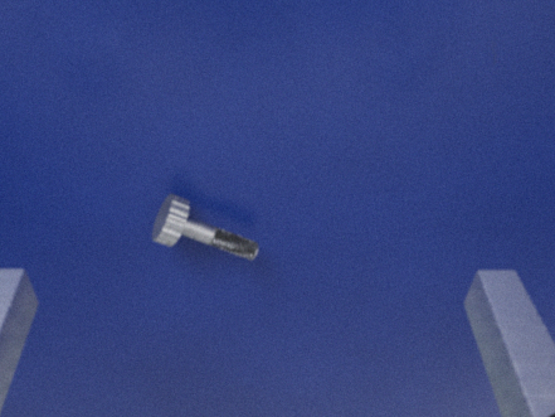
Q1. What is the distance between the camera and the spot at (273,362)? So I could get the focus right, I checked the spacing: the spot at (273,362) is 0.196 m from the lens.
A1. 0.196 m.

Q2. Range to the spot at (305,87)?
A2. 0.122 m.

